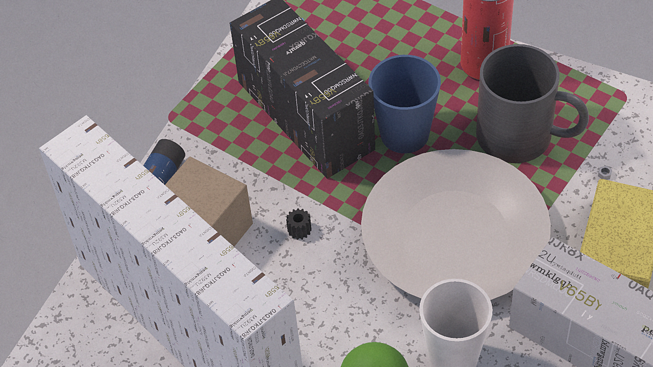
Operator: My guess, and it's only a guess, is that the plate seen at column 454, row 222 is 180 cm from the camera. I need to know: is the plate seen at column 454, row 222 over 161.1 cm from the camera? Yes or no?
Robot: No
